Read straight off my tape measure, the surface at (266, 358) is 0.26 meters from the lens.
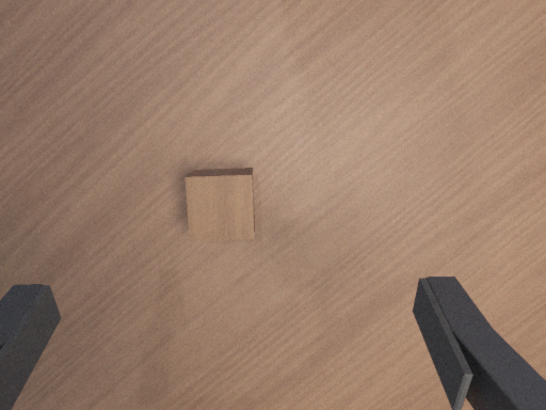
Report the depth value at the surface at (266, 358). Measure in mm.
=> 260
